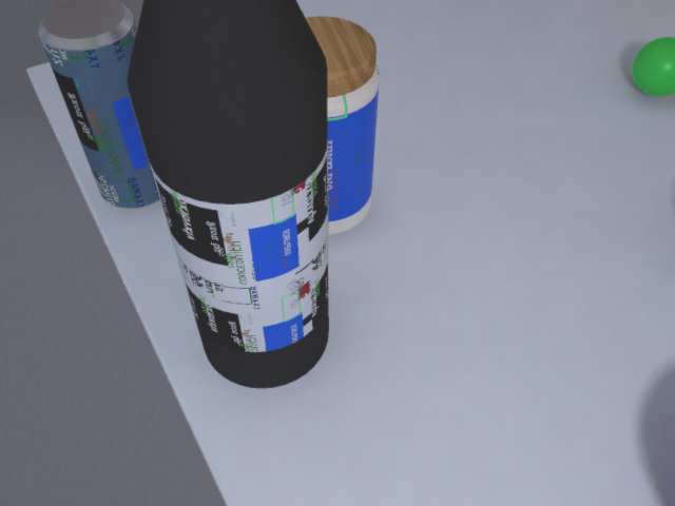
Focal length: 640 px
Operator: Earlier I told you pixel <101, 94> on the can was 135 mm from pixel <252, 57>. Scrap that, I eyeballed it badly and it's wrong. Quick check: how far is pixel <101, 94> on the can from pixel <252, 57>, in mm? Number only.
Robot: 197
